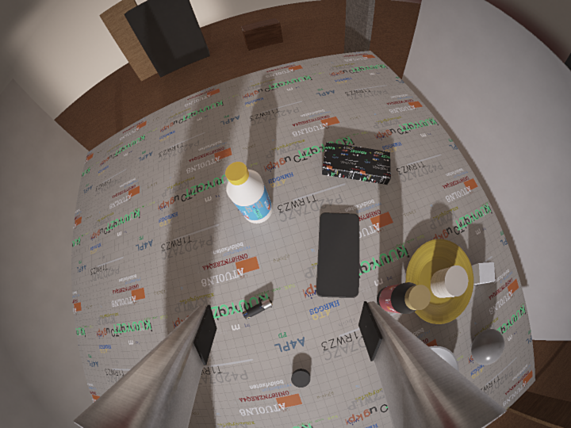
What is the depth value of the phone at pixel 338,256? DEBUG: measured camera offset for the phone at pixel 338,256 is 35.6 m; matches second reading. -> I think there's been a mix-up: it looks like 35.6 cm, not 35.6 m.
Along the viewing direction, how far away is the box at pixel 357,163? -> 39.5 cm.
